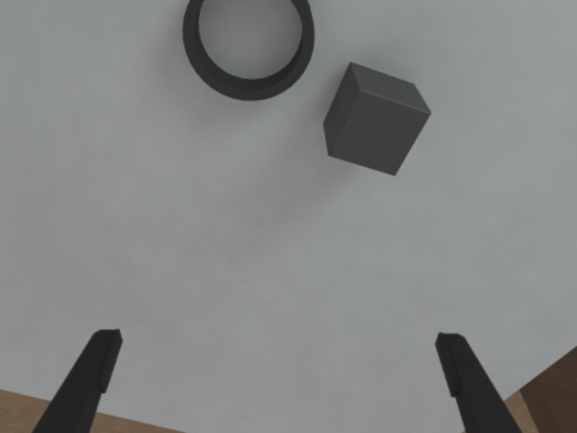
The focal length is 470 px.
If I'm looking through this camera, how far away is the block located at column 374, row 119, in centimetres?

33.3 centimetres

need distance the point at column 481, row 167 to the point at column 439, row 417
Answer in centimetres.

40.7 centimetres

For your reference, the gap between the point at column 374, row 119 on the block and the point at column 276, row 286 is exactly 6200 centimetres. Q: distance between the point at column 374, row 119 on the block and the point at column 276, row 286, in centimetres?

About 23.8 centimetres, going by the photo. Is 6200 centimetres a typo?

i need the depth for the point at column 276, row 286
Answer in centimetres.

50.9 centimetres

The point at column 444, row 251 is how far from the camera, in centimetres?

48.2 centimetres

